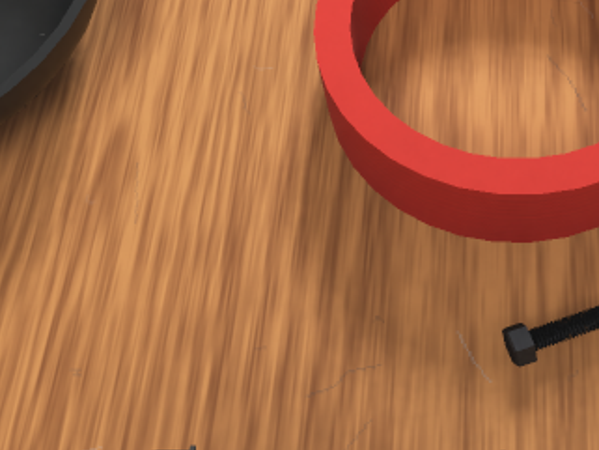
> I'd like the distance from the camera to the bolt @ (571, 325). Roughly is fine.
~0.19 m
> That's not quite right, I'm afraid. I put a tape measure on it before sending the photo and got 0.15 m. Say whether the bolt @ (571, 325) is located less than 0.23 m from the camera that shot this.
yes
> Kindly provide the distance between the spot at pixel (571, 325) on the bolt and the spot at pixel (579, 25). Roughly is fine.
~0.07 m
